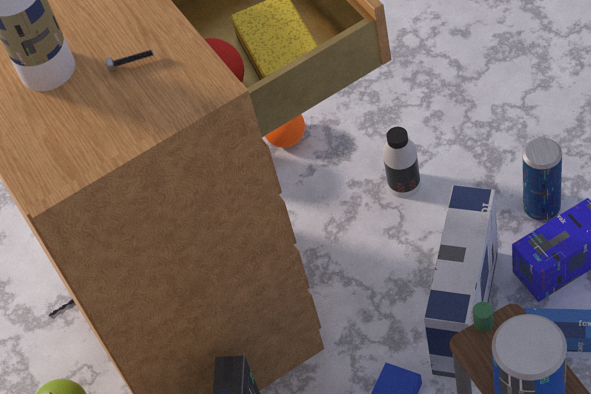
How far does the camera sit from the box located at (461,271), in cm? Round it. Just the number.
157

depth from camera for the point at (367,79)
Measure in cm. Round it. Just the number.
198

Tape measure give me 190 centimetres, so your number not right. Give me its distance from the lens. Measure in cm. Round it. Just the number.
190

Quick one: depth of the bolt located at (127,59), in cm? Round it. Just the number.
125

